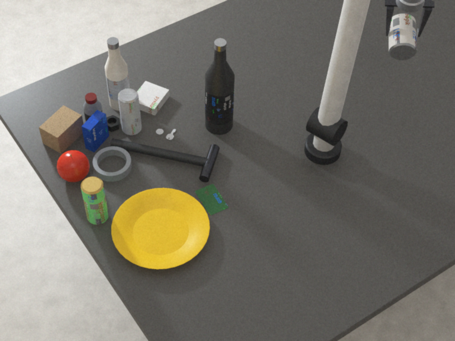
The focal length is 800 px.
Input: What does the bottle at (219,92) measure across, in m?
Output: 0.07 m
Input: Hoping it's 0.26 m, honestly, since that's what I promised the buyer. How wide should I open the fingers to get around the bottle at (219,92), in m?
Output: 0.07 m
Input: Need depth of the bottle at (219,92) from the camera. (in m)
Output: 2.03 m
